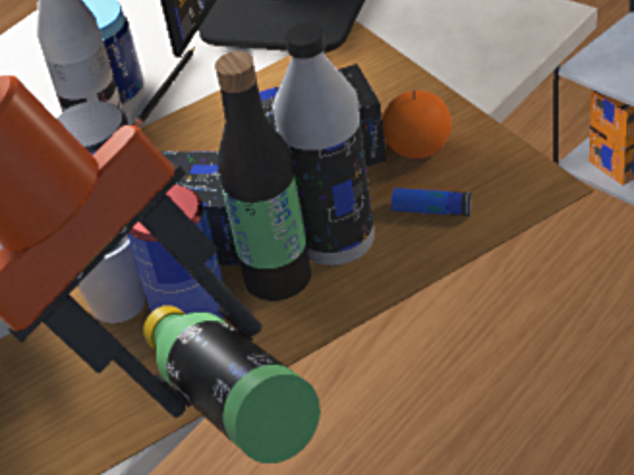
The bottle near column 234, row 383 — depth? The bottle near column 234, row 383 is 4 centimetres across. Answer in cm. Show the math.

Physical size ≈ 4.0 cm (from the question)
Edge pixels: (199, 412), (258, 346)
Size in the image = √((258 - 199)² + (412 - 346)²) = 89 px
Focal length ≈ 1250 px
Distance from the camera = focal length · physical size / size in the image = 1250 · 4.0 / 89 = 56.2 cm
